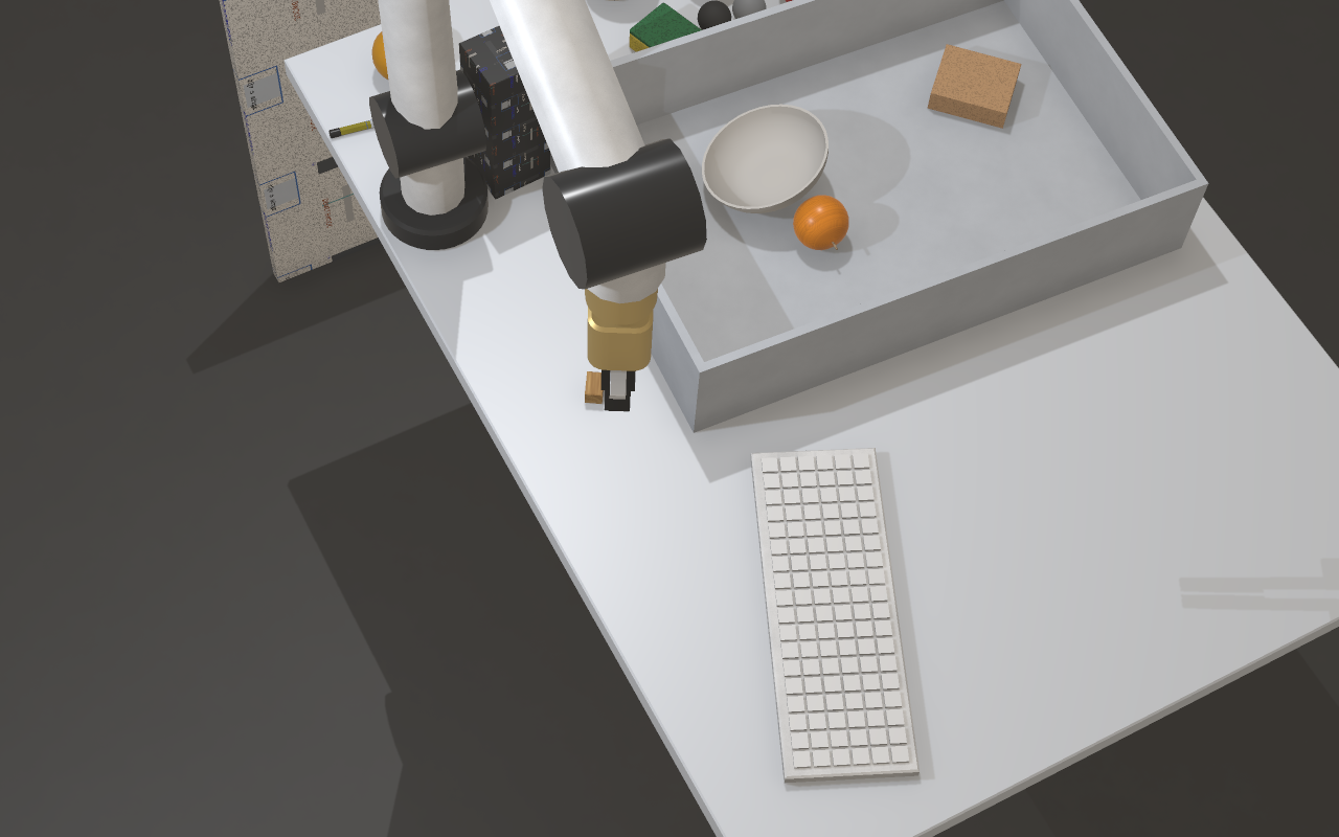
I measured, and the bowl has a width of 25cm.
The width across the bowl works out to 25cm.
